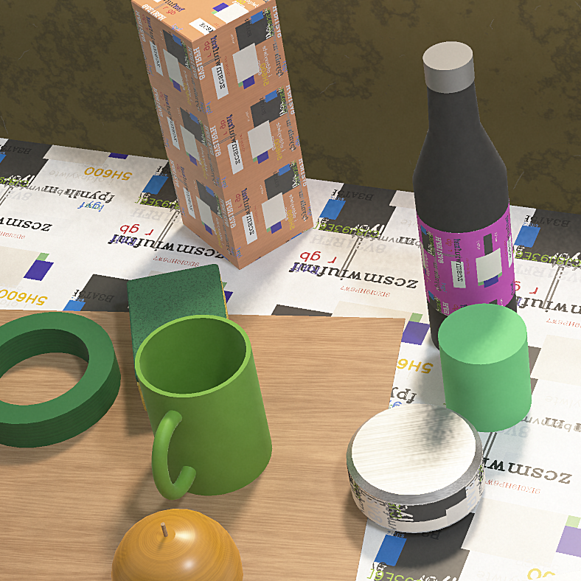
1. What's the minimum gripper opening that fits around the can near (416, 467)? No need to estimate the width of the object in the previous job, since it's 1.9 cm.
Around 8.3 cm.
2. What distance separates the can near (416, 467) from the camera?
Around 108.7 cm.
